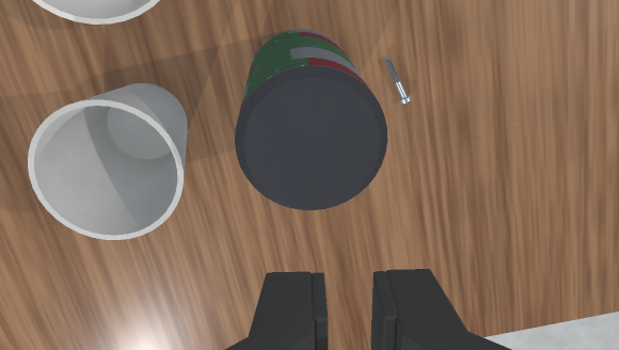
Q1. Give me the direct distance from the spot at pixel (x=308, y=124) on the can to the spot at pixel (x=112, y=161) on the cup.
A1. about 16.5 cm

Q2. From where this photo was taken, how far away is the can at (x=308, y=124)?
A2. about 21.7 cm

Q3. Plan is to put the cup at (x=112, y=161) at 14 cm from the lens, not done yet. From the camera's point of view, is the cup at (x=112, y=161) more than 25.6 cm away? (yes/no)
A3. yes

